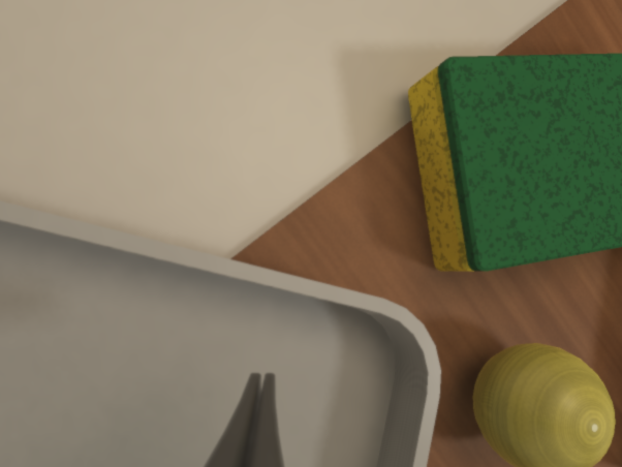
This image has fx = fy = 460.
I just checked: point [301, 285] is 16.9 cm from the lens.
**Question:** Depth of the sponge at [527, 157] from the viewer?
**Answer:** The depth is 19.9 cm.

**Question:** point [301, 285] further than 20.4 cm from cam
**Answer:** no

